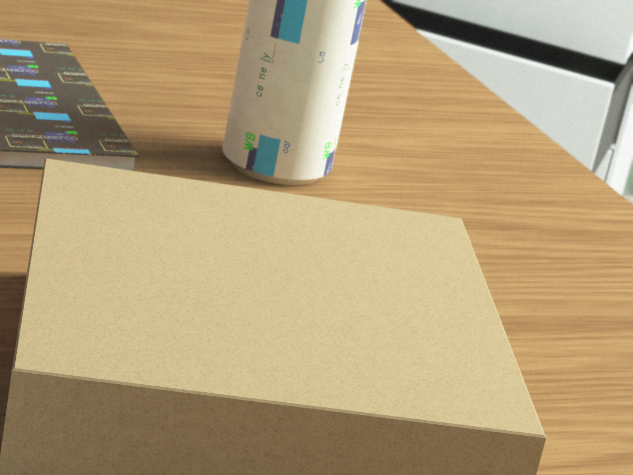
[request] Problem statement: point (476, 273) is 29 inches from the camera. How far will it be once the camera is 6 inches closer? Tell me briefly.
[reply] That would be 23 inches.
